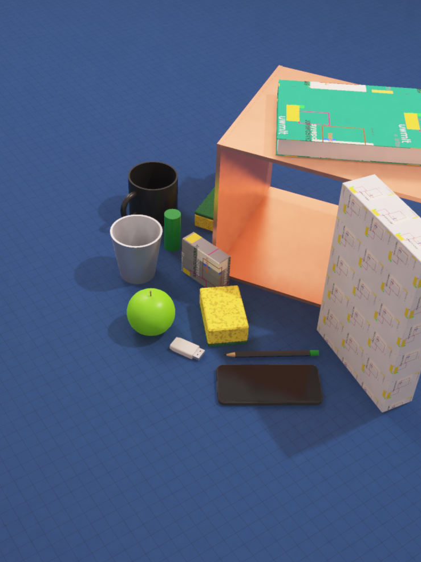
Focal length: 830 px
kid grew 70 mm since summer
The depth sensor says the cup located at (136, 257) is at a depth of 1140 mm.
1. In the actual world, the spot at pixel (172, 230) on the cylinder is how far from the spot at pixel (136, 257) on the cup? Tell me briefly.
It comes to 95 mm.
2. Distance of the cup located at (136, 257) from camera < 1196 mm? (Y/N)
Y.
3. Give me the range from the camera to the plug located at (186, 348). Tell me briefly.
Depth: 1083 mm.
